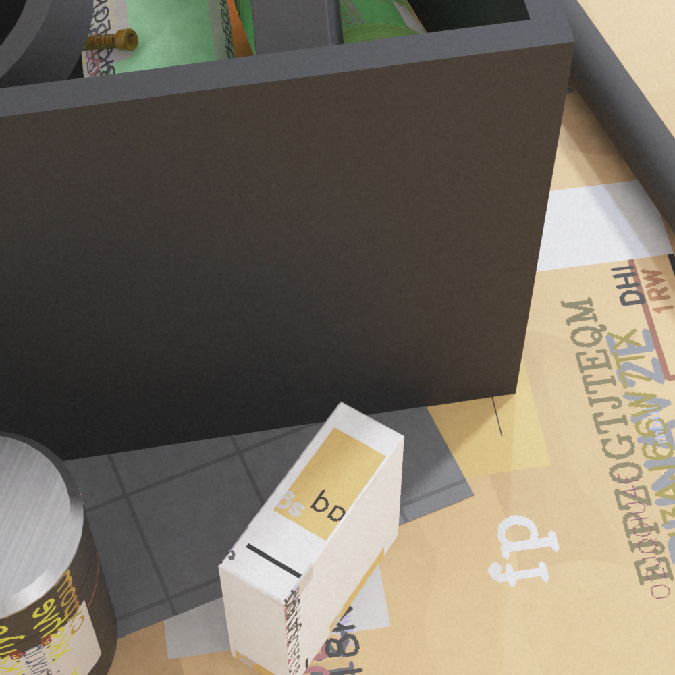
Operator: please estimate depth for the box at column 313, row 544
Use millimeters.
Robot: 582 millimeters.
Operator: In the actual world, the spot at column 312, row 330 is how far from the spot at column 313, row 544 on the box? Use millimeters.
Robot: 100 millimeters.
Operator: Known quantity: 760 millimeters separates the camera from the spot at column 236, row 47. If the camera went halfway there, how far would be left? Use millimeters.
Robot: 380 millimeters.
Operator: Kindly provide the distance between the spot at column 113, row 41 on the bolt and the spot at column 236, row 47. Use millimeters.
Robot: 94 millimeters.
